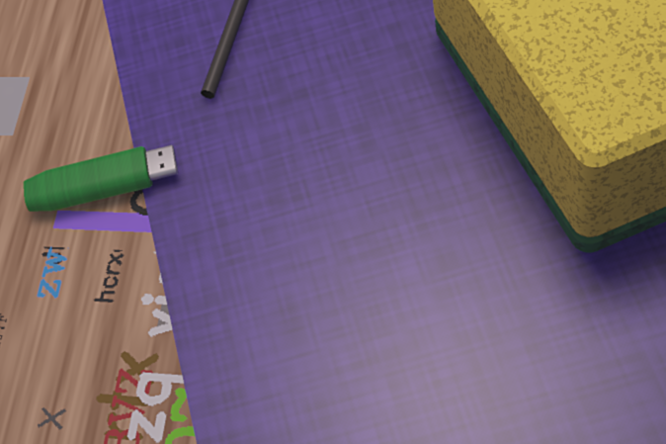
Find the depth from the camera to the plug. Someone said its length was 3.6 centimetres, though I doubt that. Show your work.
True size ≈ 3.8 cm
Edges: (24, 196), (175, 159)
Size in the image = √((175 − 24)² + (196 − 159)²) = 155 px
Focal length ≈ 1210 px
Distance = focal length × true size ÷ size in the image = 1210 × 3.8 ÷ 155 = 29.7 cm
